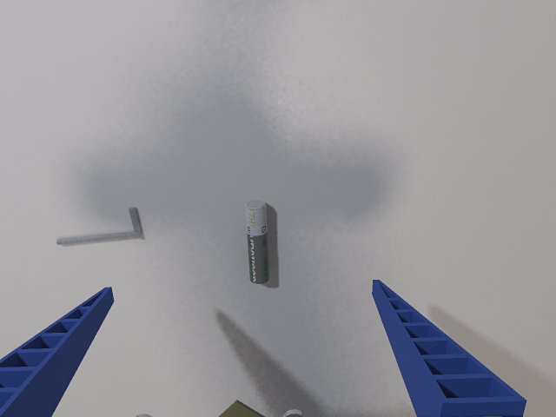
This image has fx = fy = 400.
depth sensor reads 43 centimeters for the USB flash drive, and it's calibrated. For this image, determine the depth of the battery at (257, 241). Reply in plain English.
20.5 centimeters, roughly.
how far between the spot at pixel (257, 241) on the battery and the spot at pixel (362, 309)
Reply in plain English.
8 centimeters or so.
